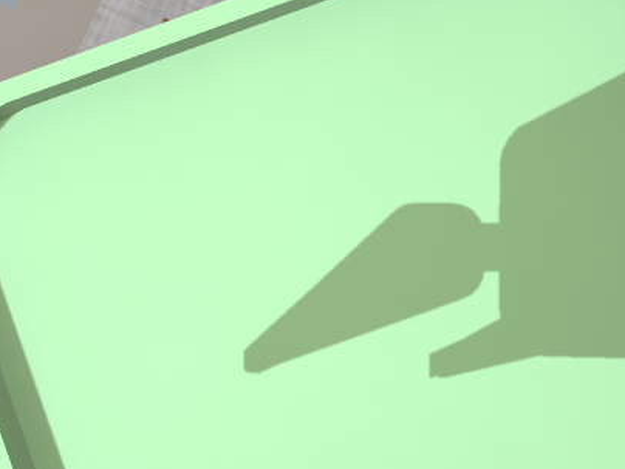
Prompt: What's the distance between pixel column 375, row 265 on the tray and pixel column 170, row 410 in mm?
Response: 70 mm

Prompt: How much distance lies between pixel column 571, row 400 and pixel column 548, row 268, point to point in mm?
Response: 36 mm

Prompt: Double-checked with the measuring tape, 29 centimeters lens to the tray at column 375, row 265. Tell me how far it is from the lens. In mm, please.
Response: 290 mm

